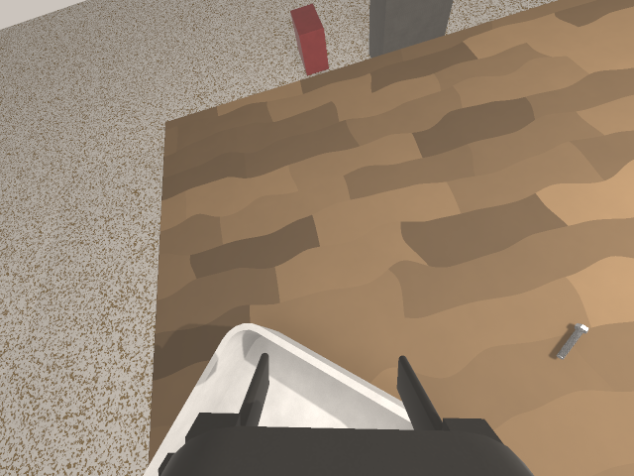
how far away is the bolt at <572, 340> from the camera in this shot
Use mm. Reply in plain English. Approximately 260 mm.
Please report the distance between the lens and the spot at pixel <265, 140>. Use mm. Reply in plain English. Approximately 454 mm.
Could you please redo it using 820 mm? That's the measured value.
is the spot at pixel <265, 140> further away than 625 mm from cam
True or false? true
